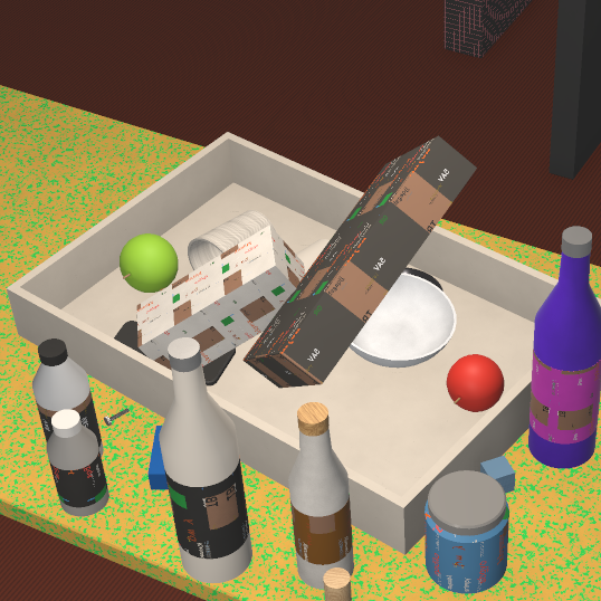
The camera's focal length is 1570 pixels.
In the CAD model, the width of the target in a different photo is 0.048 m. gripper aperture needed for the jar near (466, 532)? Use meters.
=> Around 0.08 m.
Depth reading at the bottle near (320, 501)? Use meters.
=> Around 1.55 m.
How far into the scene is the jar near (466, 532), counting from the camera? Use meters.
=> Around 1.57 m.
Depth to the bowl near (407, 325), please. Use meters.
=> Around 1.89 m.
